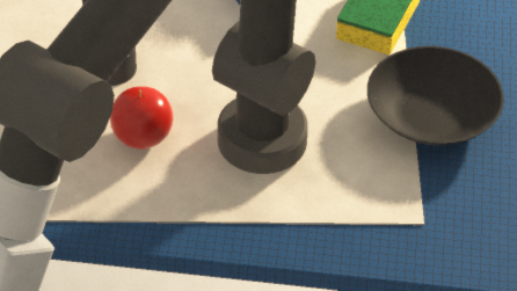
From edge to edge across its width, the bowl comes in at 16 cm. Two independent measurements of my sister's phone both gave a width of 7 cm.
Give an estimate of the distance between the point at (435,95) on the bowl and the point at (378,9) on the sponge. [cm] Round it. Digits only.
14
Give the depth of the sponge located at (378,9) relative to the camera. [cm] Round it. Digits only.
210
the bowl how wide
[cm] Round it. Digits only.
16
